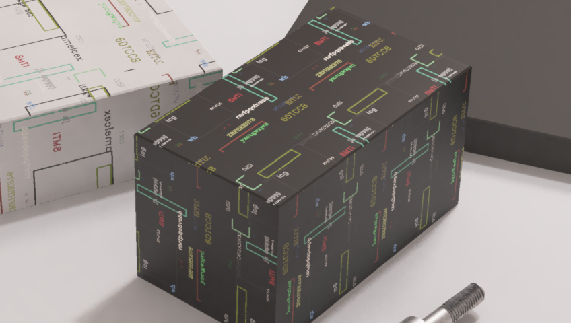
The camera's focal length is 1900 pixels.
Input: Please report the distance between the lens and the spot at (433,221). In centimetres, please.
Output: About 90.9cm.
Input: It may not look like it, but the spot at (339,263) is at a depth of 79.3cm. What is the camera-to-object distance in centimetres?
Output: 79.3cm.
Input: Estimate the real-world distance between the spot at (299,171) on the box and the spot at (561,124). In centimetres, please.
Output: About 18cm.
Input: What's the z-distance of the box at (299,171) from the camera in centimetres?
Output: About 75.3cm.
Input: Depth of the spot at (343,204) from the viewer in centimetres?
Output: About 77.5cm.
